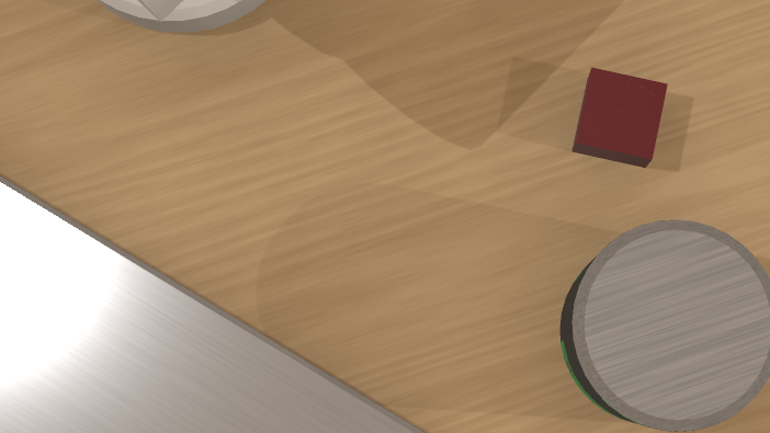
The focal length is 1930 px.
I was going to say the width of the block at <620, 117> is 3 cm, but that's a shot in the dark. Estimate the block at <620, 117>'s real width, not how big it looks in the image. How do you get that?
Distance from the camera ≈ 77.0 cm
Edges: (581, 109), (659, 126)
Size in pixels = √((659 - 581)² + (126 - 109)²) = 80 px
Real size = distance from the camera · size in pixels / focal length = 77.0 · 80 / 1930 = 3.2 cm
